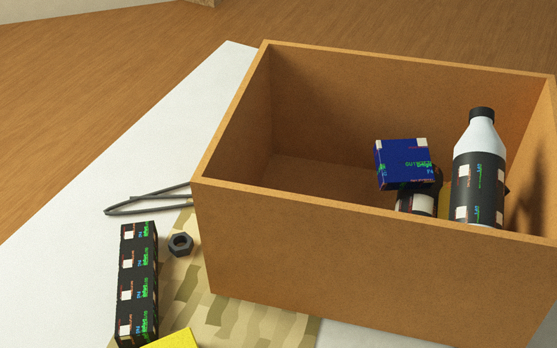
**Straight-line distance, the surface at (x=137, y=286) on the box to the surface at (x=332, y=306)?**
25.6 centimeters.

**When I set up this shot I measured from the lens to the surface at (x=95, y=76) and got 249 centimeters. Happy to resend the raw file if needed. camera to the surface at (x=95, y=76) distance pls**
249 centimeters.

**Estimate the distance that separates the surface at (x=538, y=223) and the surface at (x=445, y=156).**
22.5 centimeters.

